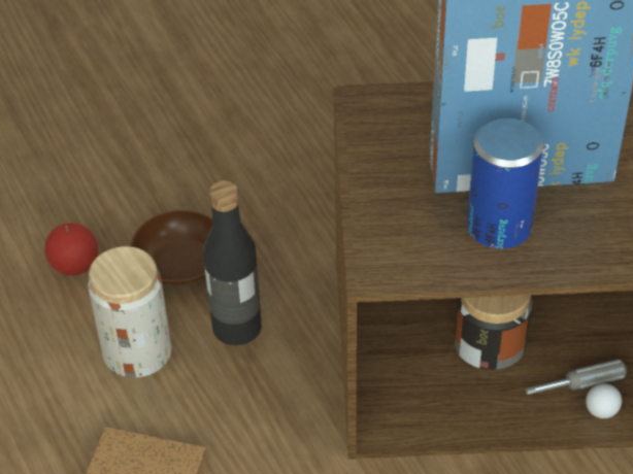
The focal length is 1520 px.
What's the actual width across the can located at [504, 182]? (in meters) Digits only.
0.06
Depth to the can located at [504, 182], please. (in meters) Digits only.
1.44
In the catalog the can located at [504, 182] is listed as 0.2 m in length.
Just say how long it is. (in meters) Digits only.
0.2
